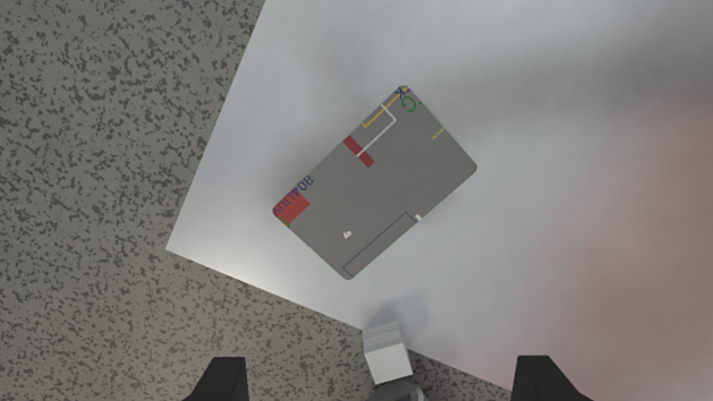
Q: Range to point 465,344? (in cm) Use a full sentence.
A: The camera depth at point 465,344 is 23.4cm.
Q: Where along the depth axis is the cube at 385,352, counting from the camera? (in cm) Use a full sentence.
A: The distance between the lens and the cube at 385,352 is 21cm.
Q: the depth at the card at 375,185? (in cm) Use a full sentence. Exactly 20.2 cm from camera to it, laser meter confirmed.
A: The distance from the camera to the card at 375,185 is 20.2cm.
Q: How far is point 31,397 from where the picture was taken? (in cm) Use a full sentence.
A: The distance from the camera to point 31,397 is 23.4cm.
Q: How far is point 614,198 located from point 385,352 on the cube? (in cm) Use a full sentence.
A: Measured in 3D, the distance from point 385,352 on the cube to point 614,198 is 13.5cm.
